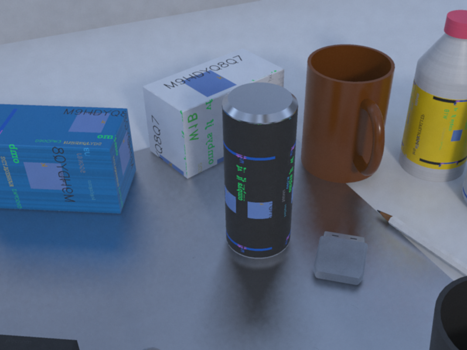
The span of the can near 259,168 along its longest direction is 13.8 cm.
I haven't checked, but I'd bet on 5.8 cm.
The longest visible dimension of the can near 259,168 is 13.8 cm.
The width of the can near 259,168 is 5.1 cm.
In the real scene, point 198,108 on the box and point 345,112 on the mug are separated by 12.9 cm, point to point.
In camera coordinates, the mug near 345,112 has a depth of 51.3 cm.
